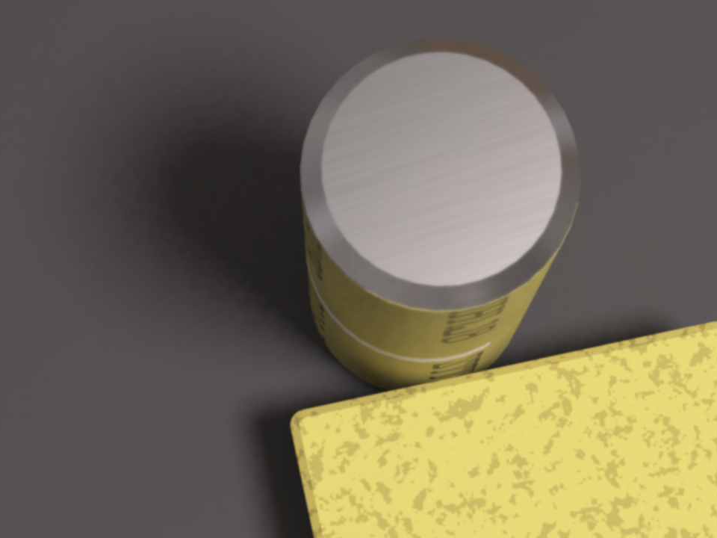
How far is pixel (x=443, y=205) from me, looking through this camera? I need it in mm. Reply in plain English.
Looks like 394 mm.
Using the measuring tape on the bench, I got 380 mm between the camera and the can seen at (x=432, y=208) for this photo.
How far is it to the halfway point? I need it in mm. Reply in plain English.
That comes to 190 mm.
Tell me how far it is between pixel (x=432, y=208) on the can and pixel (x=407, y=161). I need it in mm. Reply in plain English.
I get 10 mm.
